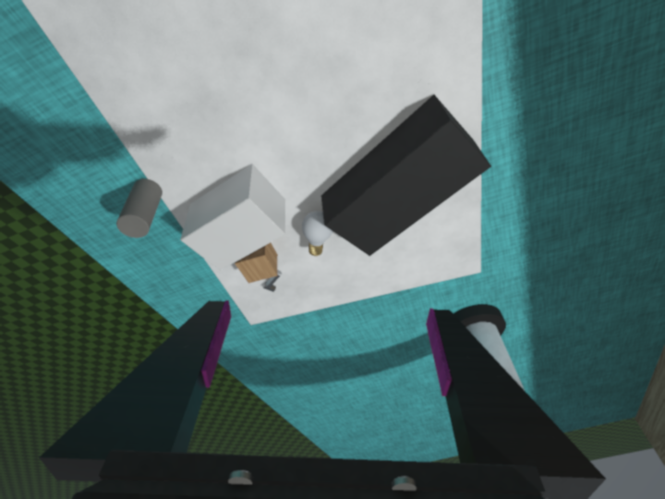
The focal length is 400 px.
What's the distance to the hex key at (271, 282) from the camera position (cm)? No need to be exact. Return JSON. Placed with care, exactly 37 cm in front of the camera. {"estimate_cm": 37}
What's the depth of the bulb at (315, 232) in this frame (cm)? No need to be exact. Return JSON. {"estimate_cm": 31}
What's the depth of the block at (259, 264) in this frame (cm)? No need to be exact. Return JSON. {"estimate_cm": 32}
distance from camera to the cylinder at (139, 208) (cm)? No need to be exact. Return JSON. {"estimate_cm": 27}
